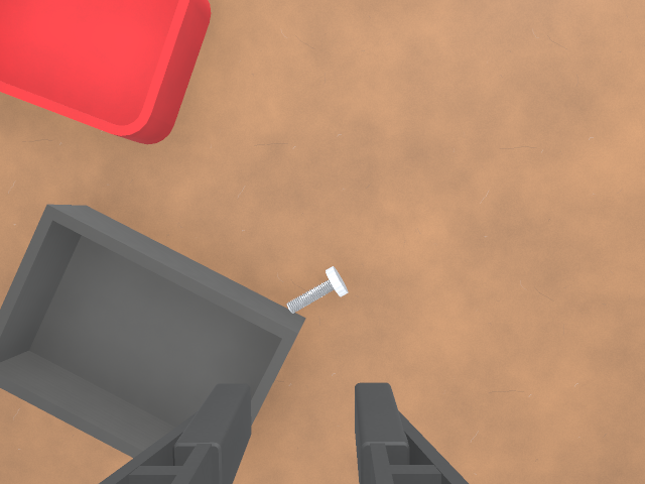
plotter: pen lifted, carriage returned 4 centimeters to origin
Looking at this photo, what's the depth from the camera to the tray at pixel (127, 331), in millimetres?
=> around 309 mm
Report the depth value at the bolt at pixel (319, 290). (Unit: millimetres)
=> around 288 mm
